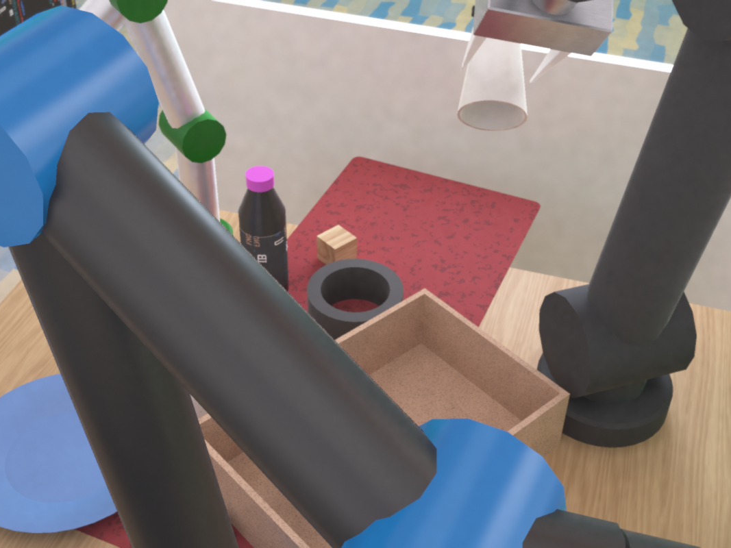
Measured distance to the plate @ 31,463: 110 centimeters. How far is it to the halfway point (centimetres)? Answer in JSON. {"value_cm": 55}
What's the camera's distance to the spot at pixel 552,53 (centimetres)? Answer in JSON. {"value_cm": 121.7}
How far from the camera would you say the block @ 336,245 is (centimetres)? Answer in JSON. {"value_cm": 134.1}
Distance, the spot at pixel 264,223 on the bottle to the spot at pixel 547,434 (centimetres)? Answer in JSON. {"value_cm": 41.4}
